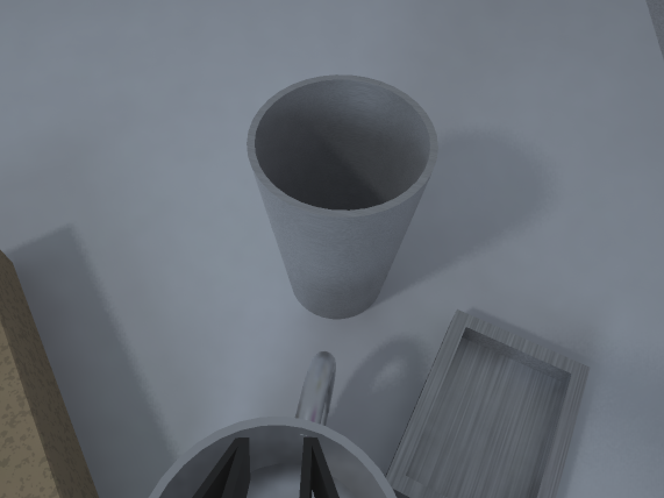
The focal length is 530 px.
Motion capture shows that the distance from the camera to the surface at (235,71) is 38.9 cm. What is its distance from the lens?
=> 38.9 cm
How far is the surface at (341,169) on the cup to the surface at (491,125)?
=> about 15 cm
